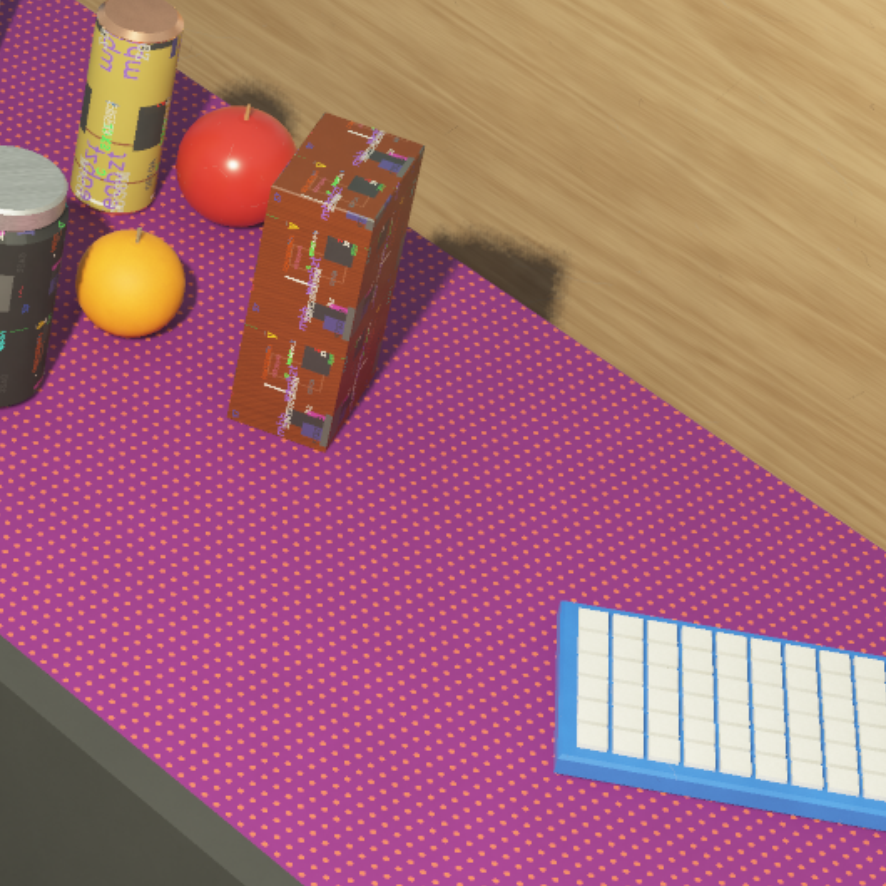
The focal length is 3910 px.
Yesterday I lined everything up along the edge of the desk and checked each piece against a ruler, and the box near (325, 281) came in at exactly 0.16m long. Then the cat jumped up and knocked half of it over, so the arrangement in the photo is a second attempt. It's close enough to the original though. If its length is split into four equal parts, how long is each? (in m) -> Going by the figure you gave, it's 0.04m.
